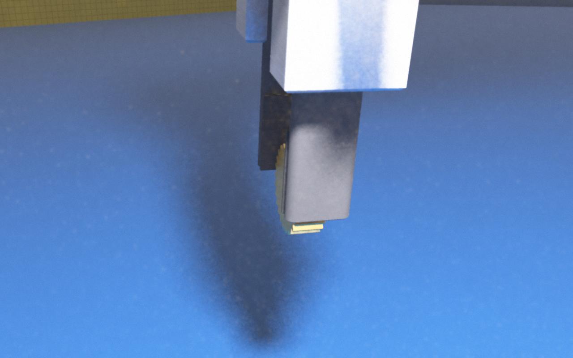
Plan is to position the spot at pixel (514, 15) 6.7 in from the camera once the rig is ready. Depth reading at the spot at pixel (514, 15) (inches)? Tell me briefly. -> Maybe 101.6 in.
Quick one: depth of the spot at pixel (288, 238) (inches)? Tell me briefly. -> It's 18 in away.
